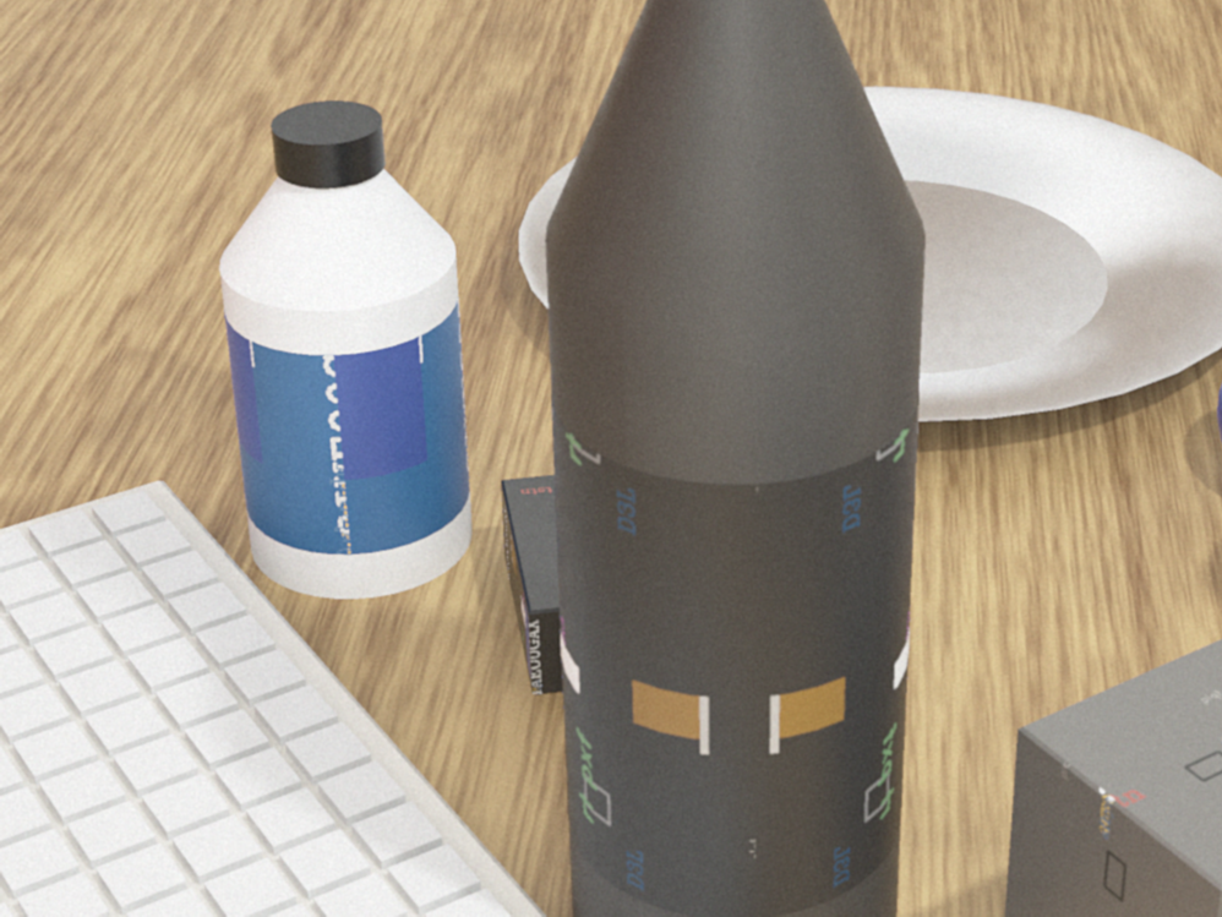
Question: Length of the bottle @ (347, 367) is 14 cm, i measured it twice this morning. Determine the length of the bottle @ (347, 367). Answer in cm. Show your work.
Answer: Actual span ≈ 14.0 cm, as given
Answer: 14.0 cm
